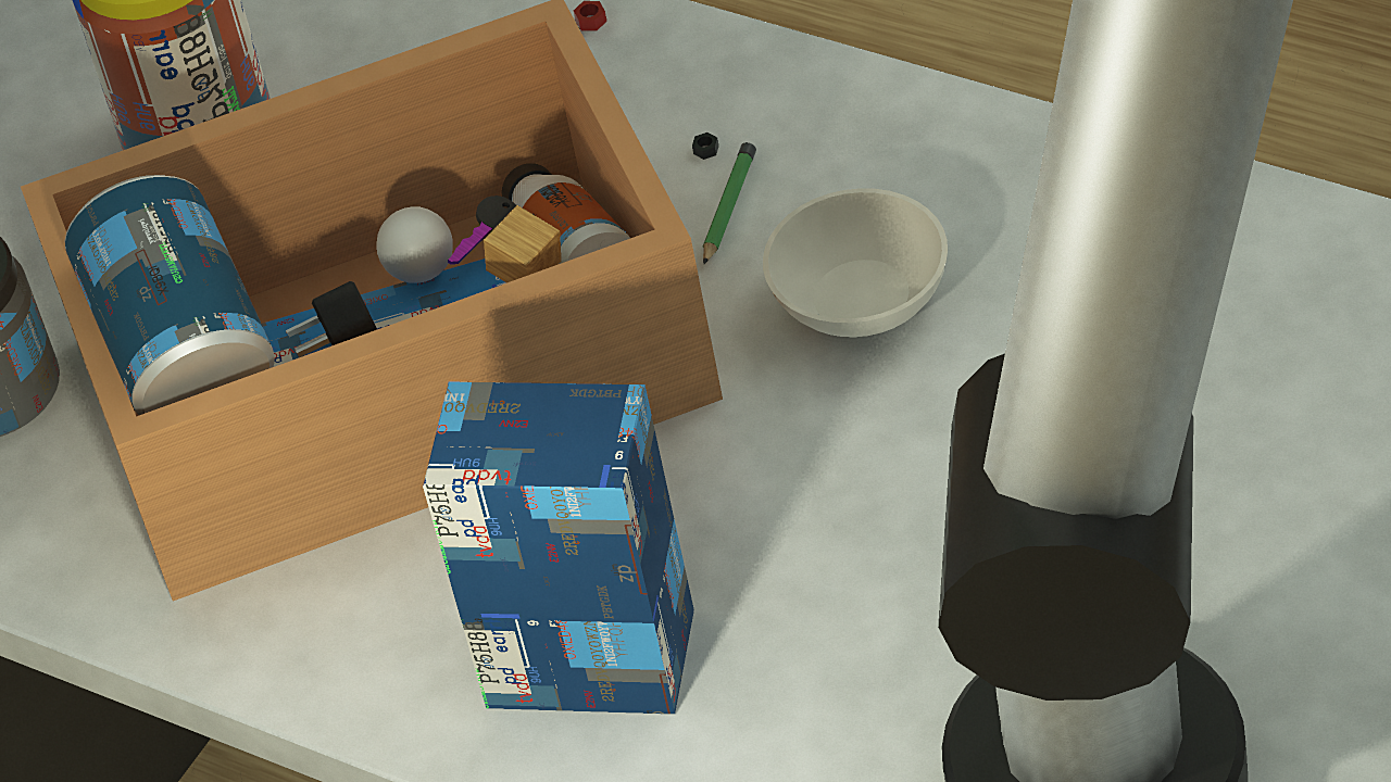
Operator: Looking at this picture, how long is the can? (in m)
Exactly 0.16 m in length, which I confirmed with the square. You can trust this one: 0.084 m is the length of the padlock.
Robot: 0.16 m
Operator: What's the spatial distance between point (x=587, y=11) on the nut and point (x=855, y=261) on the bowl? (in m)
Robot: 0.36 m
